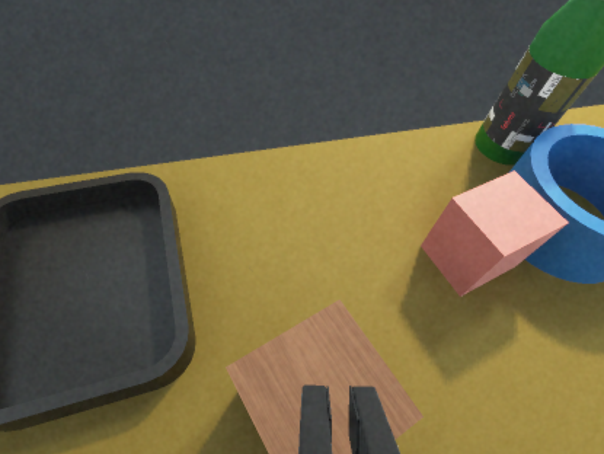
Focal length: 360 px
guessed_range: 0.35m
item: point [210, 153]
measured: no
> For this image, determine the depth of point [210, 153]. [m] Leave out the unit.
1.259
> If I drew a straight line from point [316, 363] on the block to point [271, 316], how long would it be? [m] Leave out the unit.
0.07
